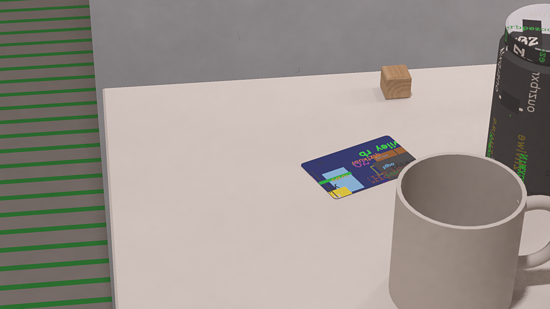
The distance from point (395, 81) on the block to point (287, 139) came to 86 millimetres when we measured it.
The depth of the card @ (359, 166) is 821 millimetres.
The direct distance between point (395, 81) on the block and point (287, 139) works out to 86 millimetres.
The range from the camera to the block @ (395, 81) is 876 millimetres.
